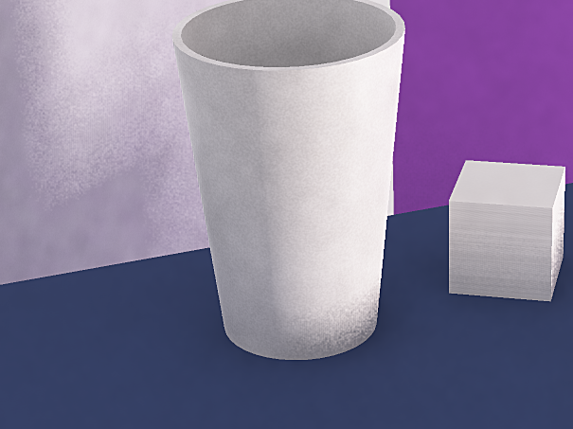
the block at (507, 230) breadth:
4cm
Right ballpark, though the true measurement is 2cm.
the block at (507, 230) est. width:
2cm
